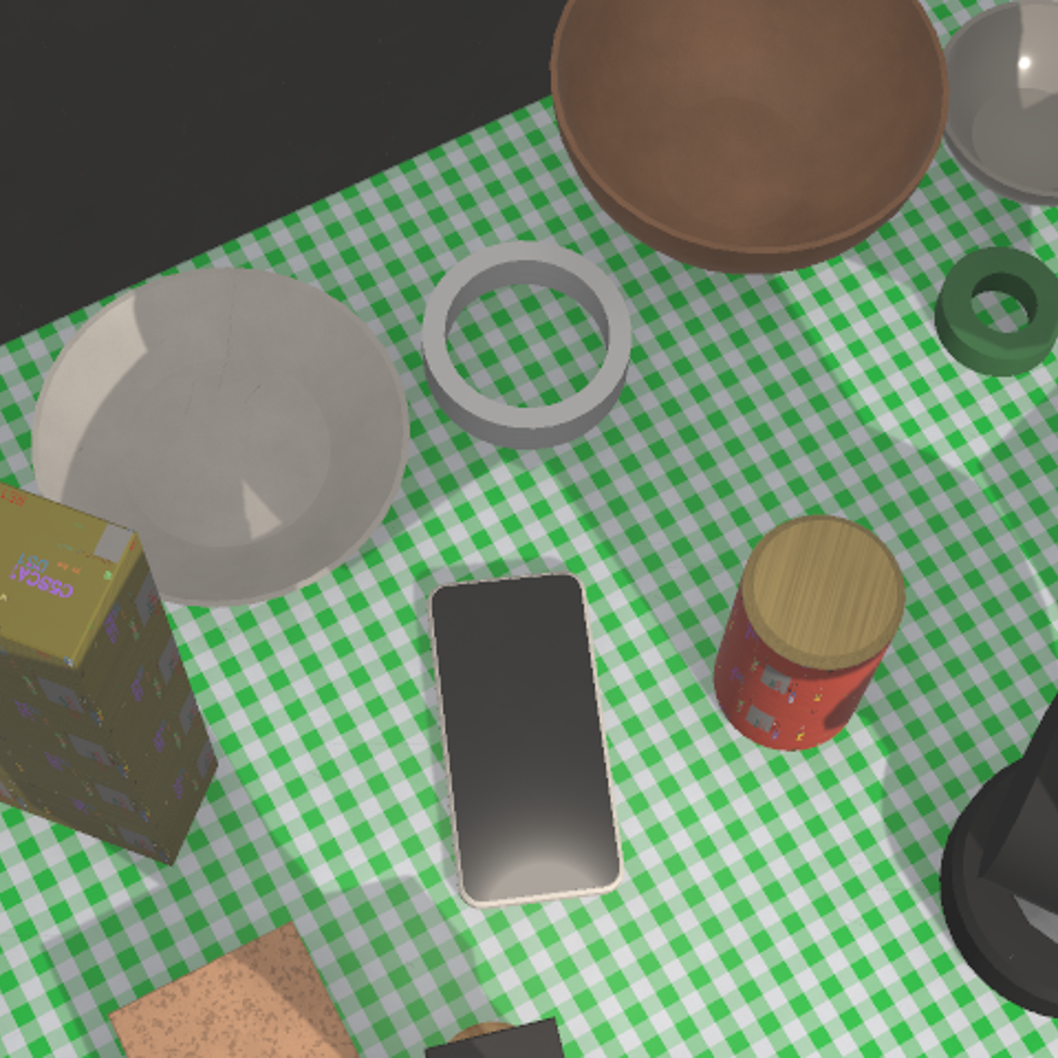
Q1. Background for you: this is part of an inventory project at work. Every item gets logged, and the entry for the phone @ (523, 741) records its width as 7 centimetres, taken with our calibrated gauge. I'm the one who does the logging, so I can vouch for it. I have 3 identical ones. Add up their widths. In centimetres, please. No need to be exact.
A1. 21 centimetres

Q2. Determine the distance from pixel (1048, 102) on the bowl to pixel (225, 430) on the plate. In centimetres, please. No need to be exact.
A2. 44 centimetres

